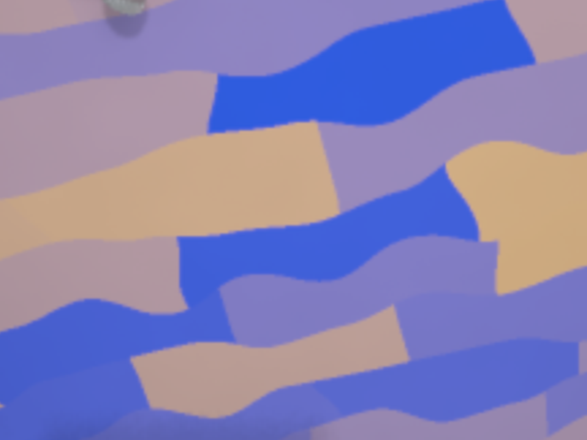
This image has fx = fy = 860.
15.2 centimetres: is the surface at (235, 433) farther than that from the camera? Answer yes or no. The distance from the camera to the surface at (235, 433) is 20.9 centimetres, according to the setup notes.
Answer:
Yes.
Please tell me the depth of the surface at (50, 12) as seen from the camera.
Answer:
13.8 centimetres.
